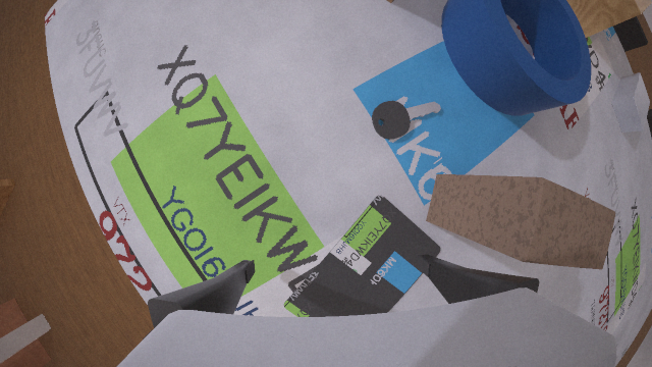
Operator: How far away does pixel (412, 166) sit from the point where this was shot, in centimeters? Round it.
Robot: 15
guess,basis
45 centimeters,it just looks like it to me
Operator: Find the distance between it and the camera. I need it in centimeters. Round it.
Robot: 15
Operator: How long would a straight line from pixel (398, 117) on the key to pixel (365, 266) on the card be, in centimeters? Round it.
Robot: 9
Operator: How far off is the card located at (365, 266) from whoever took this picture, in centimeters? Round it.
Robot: 15
